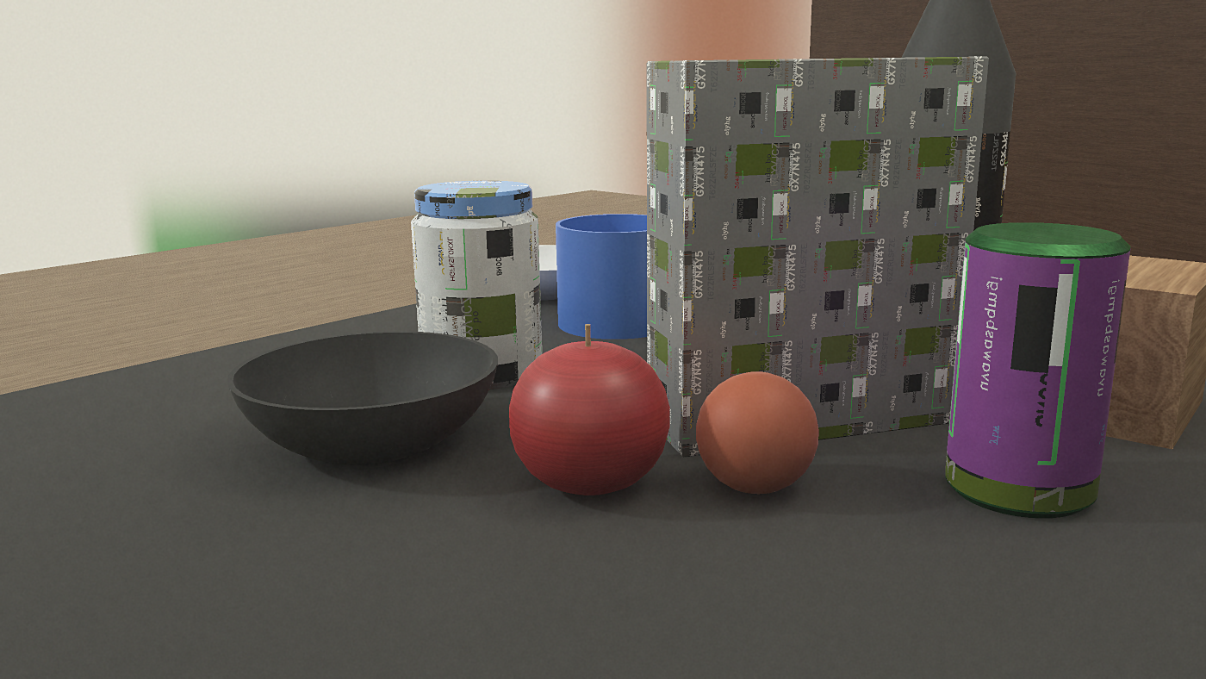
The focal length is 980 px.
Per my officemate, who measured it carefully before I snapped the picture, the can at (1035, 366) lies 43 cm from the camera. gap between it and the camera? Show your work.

Depth: about 43.0 cm (your figure)
There's nothing to calculate: the depth is 43.0 cm.
